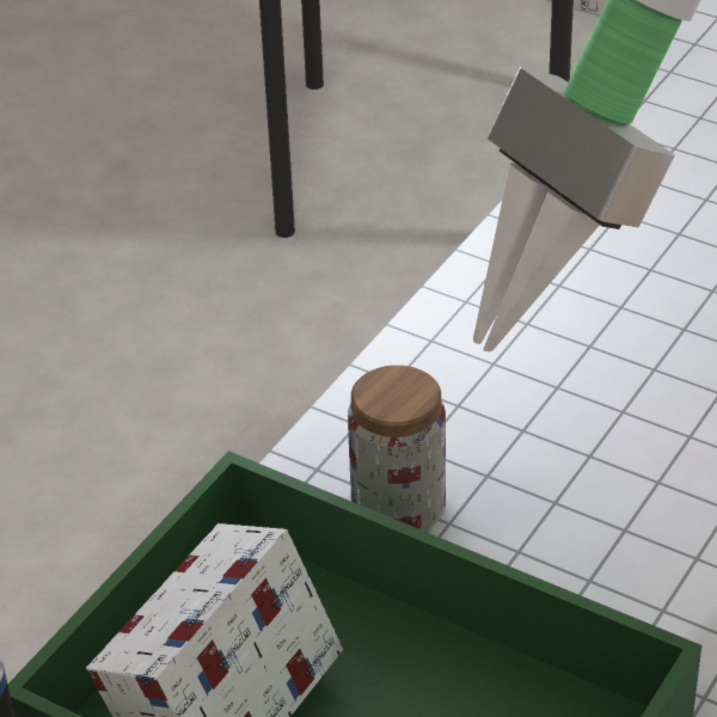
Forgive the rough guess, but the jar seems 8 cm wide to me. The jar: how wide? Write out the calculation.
Depth ≈ 146.5 cm
Edges: (349, 447), (445, 447)
Apparent size = 445 - 349 = 96 px
Focal length ≈ 2000 px
Actual size = depth · apparent size / focal length = 146.5 · 96 / 2000 = 7.0 cm
